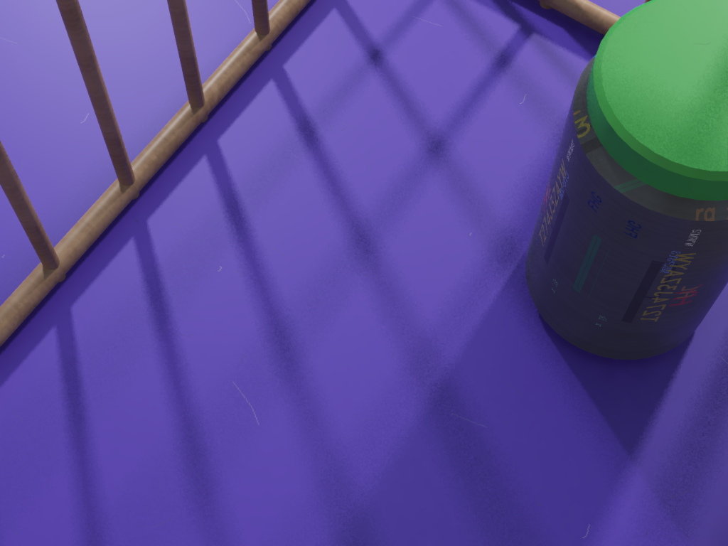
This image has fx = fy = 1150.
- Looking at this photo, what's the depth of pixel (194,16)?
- 51.7 centimetres
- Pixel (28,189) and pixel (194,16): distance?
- 11 centimetres
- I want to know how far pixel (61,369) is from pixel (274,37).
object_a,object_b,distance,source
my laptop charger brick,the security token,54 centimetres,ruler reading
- 17.1 centimetres
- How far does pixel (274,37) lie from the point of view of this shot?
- 50.3 centimetres
